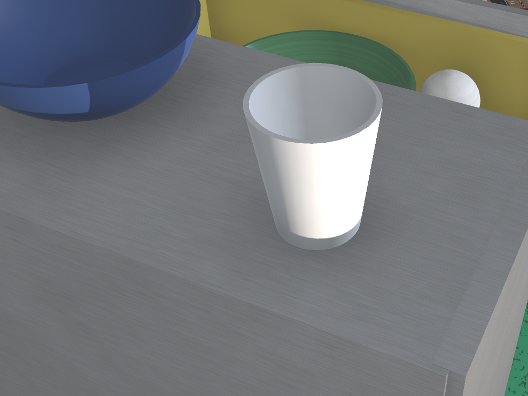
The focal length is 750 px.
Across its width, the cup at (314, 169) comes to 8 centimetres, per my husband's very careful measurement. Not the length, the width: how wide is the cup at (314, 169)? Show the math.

Actual size: about 8.0 cm (as stated)
No estimate is needed, so the answer is 8.0 cm.
